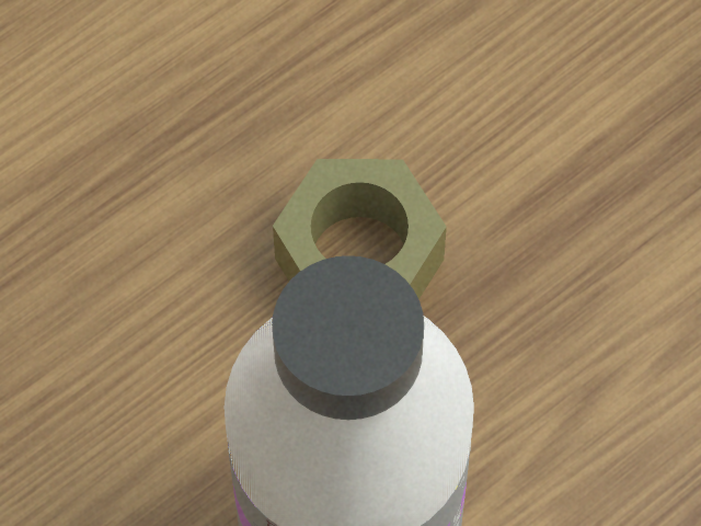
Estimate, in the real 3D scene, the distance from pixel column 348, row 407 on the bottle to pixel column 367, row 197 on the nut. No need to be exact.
About 17 centimetres, straight-line.
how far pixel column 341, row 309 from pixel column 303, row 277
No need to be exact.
Roughly 1 centimetre.
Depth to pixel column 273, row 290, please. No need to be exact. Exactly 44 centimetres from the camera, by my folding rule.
You said it's 44 centimetres.
